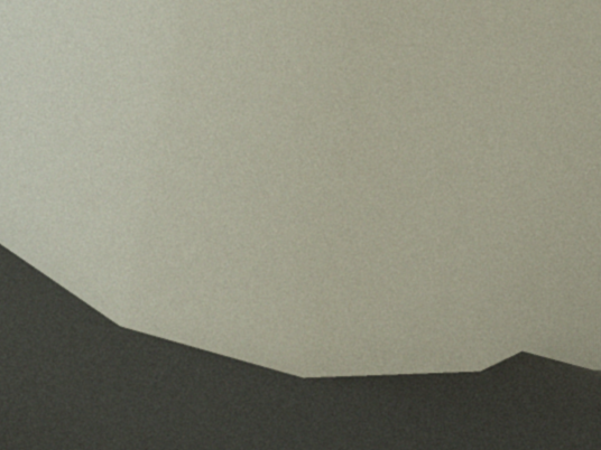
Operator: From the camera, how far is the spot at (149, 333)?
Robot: Somewhere near 0.245m.
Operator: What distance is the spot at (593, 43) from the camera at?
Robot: Depth: 0.266m.
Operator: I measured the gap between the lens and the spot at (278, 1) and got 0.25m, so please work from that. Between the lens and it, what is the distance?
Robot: 0.25m, going by the figure you gave.
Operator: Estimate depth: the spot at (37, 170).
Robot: The camera is 0.253m from the spot at (37, 170).
